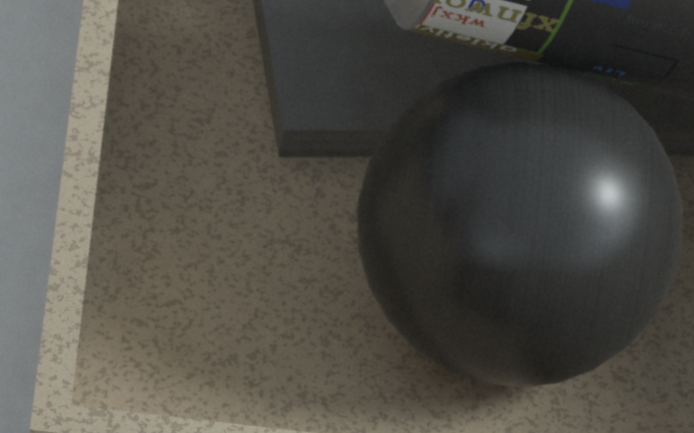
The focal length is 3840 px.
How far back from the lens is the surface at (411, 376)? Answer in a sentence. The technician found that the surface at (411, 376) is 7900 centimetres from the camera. Roughly 80 centimetres. The 7900 centimetres figure must have the wrong number or unit.
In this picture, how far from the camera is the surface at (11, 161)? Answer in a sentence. Its depth is about 83.2 centimetres.
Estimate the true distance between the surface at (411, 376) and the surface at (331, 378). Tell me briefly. Estimated: 1.7 centimetres.
